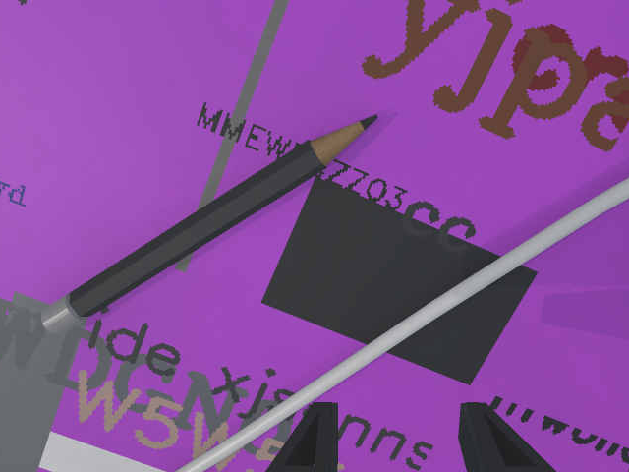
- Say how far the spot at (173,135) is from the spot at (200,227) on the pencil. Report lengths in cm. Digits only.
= 2.5
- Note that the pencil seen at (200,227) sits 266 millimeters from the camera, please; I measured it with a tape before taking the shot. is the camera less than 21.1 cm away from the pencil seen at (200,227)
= Nope
